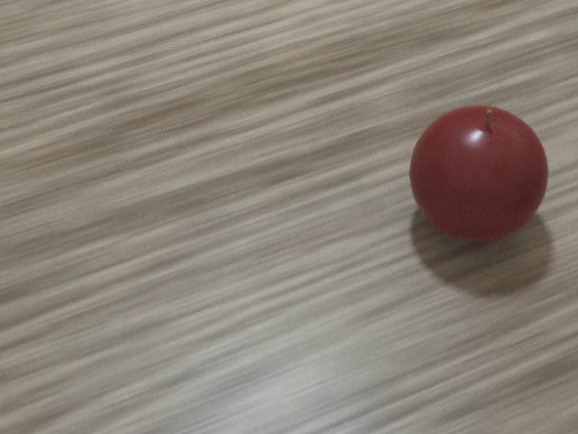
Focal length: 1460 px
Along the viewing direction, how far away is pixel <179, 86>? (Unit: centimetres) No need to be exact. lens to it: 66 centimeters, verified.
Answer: The camera is 66 centimeters from pixel <179, 86>.
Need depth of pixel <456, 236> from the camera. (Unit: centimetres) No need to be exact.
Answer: It's 59 centimeters away.
